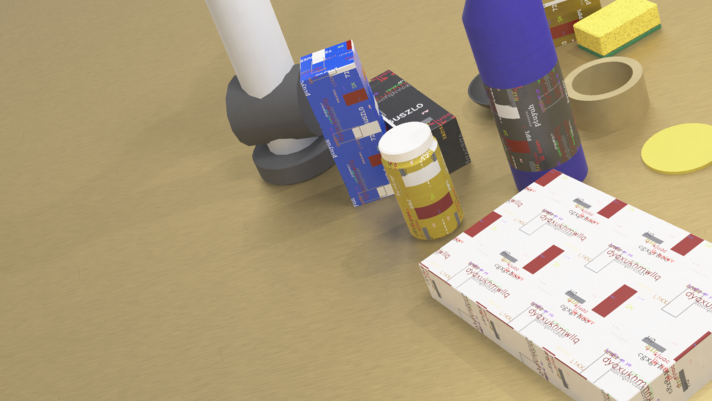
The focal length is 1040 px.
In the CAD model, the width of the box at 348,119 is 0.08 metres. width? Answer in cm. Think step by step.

Physical size = 8.0 cm (from the question)
Answer: 8.0 cm
